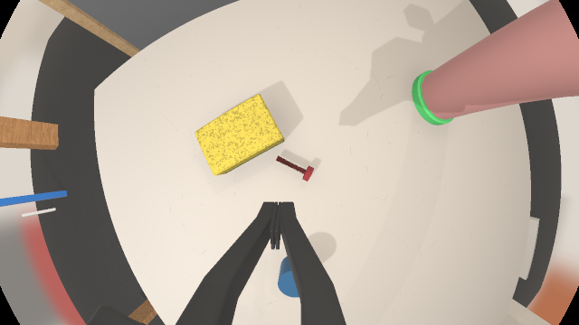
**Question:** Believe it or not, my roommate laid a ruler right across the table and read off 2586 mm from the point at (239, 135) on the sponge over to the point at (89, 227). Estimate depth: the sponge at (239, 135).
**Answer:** The z-distance from the camera to the sponge at (239, 135) is 263 mm.

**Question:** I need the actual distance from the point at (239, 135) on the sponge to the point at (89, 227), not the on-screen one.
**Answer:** The straight-line distance between the point at (239, 135) on the sponge and the point at (89, 227) is 2586 mm.

